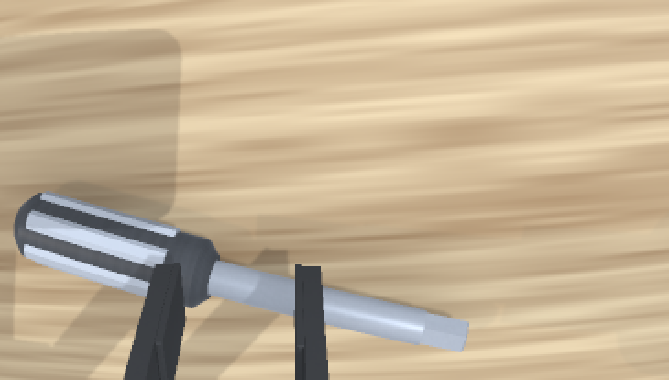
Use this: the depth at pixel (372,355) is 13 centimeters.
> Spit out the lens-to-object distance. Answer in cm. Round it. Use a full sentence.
Measured from the camera, pixel (372,355) is 13 centimeters away.
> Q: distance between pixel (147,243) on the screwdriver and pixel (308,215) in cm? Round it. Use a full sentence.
A straight line from pixel (147,243) on the screwdriver to pixel (308,215) would be 3 centimeters long.
